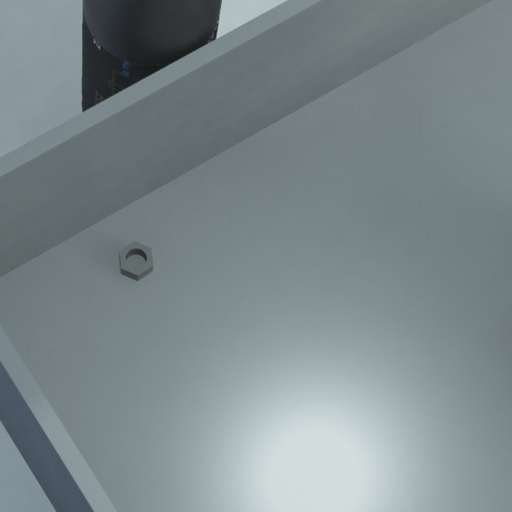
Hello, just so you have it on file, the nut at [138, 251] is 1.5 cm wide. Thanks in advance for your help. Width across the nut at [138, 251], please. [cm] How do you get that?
True size ~ 1.5 cm, as given
There's nothing to calculate: the width is 1.5 cm.
